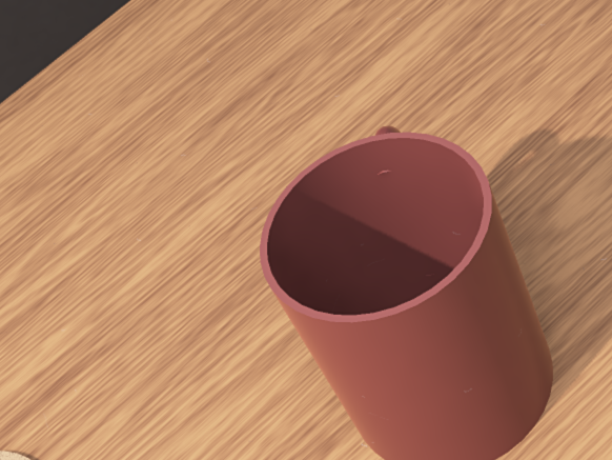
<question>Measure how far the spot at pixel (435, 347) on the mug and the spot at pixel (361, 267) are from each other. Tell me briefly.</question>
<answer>0.094m or so.</answer>
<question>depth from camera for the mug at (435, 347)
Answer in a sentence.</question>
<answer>It's about 0.441m away.</answer>
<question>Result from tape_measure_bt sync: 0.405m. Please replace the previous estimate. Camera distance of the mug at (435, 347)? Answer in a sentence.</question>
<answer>You said it's 0.405m.</answer>
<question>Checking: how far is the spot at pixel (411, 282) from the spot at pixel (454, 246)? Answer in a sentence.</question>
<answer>It comes to 0.03m.</answer>
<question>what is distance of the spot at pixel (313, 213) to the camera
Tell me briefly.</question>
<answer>Depth: 0.455m.</answer>
